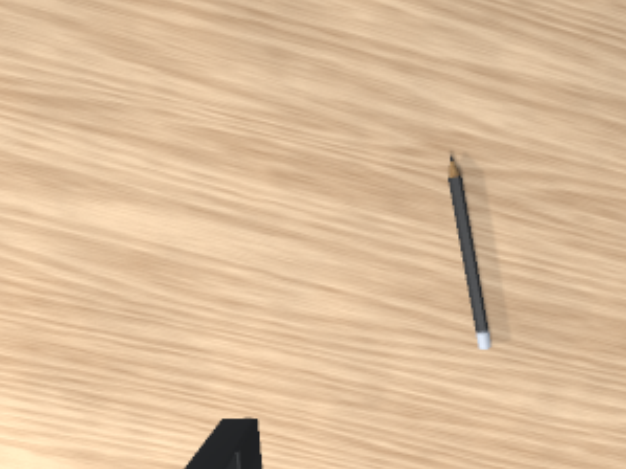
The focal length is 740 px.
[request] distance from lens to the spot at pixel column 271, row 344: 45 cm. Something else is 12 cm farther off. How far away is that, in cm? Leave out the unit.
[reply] 57
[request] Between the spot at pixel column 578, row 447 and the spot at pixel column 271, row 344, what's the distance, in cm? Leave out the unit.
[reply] 20.2
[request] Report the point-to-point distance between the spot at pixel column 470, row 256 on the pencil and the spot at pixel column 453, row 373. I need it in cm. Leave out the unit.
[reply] 7.6
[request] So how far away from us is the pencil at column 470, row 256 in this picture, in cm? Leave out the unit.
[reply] 41.6
